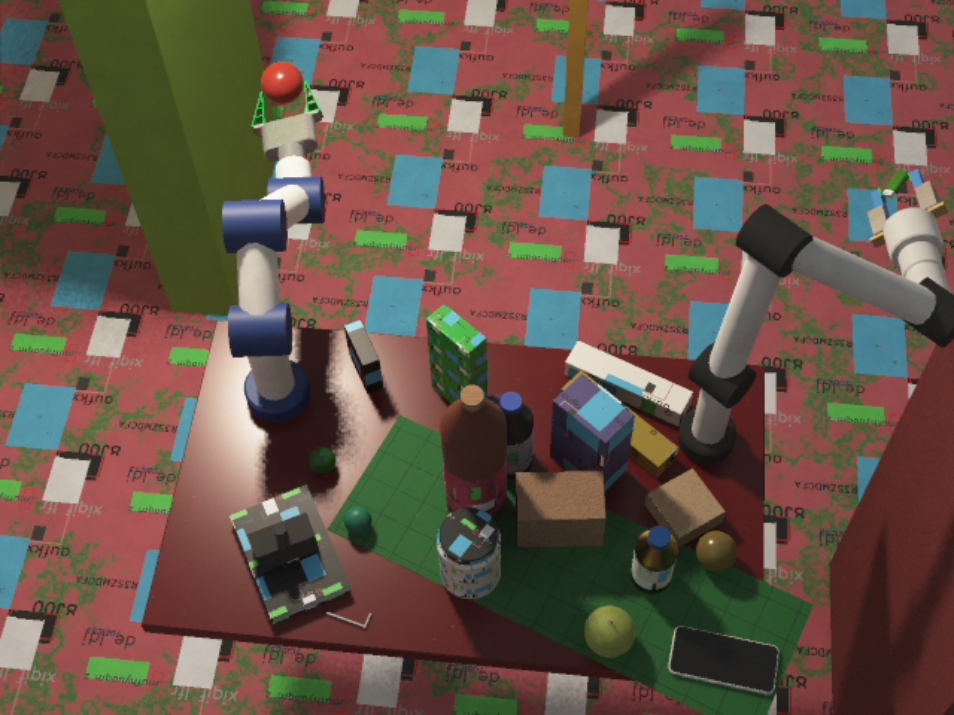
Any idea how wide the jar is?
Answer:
0.08 metres
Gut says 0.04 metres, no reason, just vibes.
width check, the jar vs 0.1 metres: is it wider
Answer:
no
